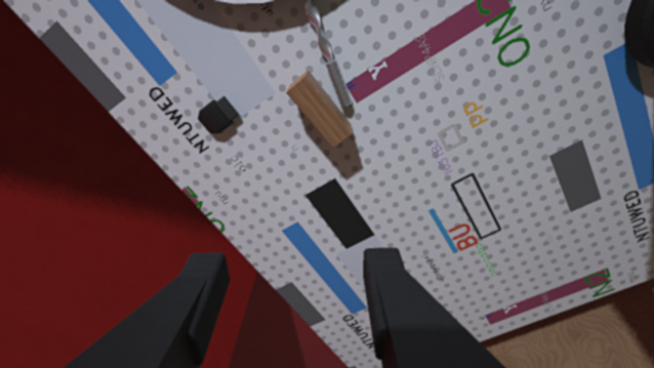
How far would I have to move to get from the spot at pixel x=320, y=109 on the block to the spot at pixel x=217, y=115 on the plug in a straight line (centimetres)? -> 9.4
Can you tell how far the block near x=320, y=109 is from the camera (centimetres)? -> 27
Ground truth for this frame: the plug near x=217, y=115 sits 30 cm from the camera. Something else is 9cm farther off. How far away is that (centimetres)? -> 39
